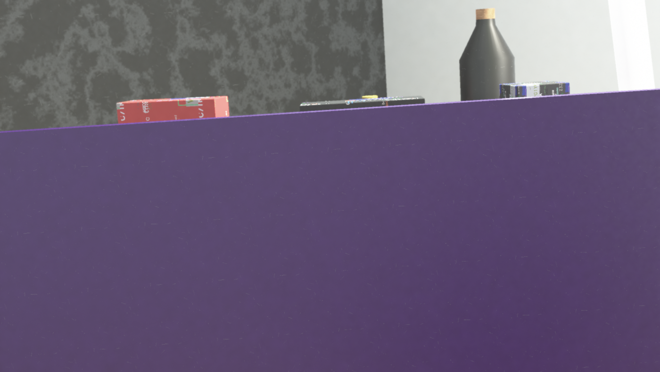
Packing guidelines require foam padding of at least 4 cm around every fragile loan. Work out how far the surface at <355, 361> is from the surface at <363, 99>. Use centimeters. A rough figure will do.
42
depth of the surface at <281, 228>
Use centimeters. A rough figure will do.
107
